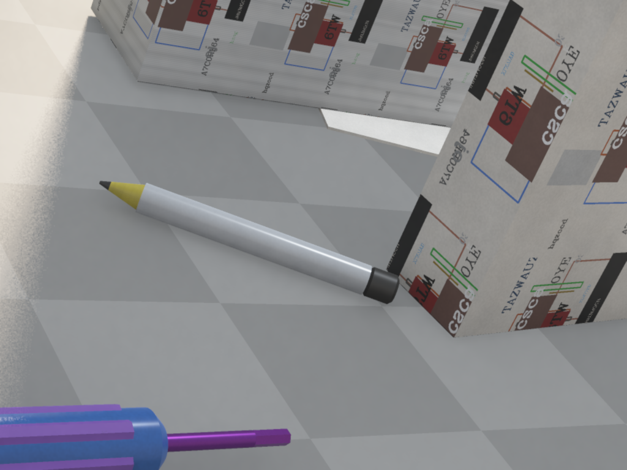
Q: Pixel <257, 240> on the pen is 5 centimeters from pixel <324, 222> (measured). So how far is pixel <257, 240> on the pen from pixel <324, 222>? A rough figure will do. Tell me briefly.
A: I get 5 centimeters.
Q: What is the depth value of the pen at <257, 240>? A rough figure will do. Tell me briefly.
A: That's 43 centimeters.
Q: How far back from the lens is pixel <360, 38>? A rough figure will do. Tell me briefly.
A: The depth is 55 centimeters.
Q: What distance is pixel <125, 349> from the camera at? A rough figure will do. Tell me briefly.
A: The depth is 37 centimeters.
